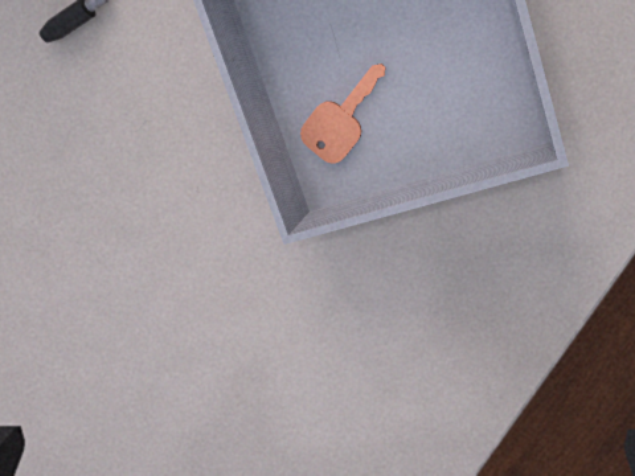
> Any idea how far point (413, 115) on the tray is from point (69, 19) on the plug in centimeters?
15.8 centimeters.
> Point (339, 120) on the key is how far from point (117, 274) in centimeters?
14.4 centimeters.
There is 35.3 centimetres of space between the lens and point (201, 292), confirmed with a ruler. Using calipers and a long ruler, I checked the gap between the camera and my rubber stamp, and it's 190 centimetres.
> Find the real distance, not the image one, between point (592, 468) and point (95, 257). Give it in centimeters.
100.2 centimeters.
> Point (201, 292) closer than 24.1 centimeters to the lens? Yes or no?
No.
